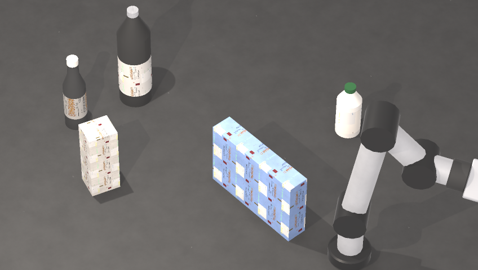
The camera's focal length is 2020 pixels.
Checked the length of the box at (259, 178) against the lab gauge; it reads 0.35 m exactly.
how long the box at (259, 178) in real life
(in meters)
0.35 m
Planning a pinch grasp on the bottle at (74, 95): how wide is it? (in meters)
Roughly 0.07 m
